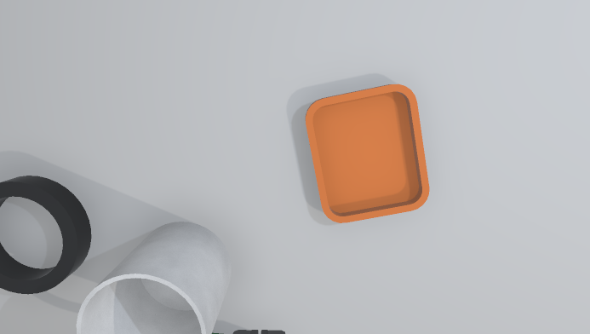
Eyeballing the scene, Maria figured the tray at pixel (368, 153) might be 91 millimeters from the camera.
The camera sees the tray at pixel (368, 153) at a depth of 353 millimeters.
